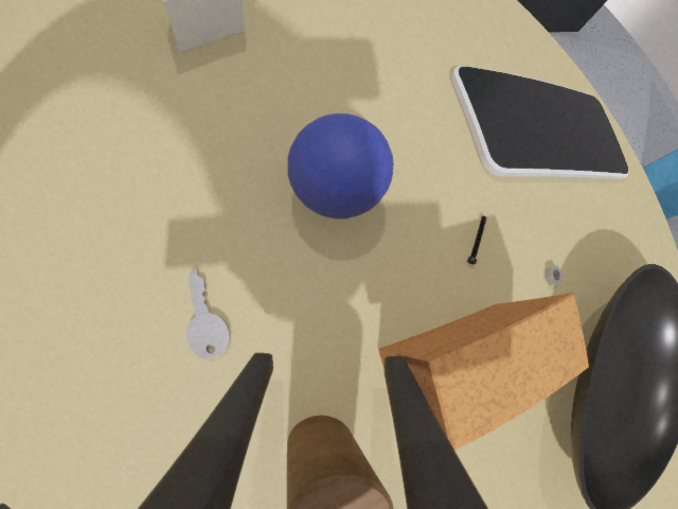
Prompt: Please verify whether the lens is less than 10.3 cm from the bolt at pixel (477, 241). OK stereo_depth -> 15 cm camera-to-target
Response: No.

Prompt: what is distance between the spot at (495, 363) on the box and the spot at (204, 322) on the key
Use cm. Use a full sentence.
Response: The straight-line distance between the spot at (495, 363) on the box and the spot at (204, 322) on the key is 10.8 cm.

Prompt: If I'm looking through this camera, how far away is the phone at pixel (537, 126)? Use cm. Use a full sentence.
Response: In camera coordinates, the phone at pixel (537, 126) has a depth of 16.9 cm.

